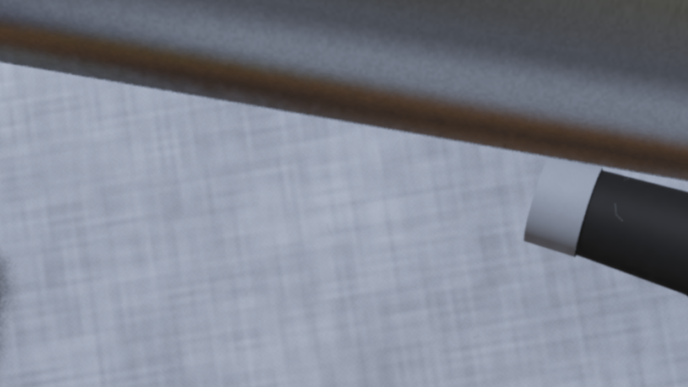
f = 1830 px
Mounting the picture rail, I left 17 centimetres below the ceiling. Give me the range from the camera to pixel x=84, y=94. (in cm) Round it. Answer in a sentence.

Relative to the camera, pixel x=84, y=94 sits at a depth of 83 centimetres.

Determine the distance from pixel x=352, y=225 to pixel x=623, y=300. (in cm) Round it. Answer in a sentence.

A string stretched from pixel x=352, y=225 to pixel x=623, y=300 would measure 12 centimetres.

